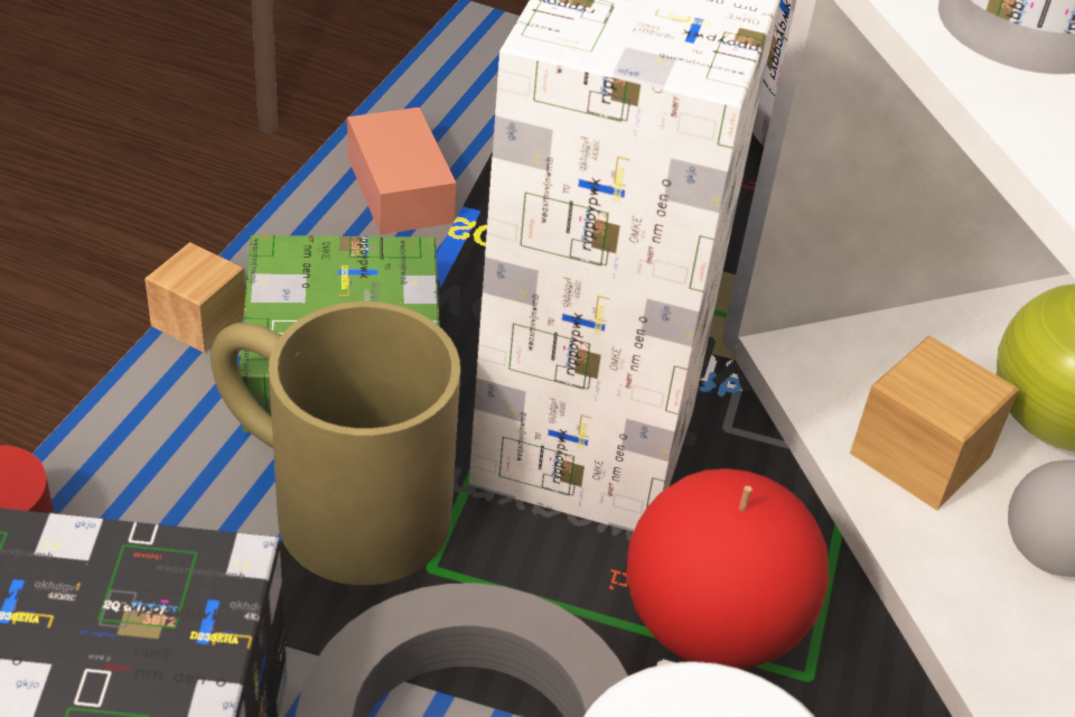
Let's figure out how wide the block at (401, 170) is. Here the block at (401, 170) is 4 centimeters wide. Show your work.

Actual span = 4.0 cm (as stated)
There's nothing to calculate: the width is 4.0 cm.
